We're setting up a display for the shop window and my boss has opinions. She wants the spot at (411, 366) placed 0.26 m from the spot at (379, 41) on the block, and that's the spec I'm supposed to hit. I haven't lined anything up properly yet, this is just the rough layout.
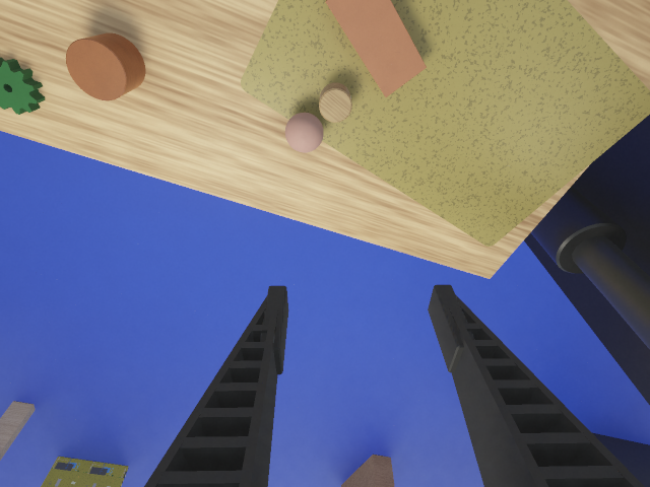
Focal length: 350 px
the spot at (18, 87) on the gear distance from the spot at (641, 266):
0.831 m.
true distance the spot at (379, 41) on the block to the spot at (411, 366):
1.705 m.
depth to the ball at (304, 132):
0.367 m.
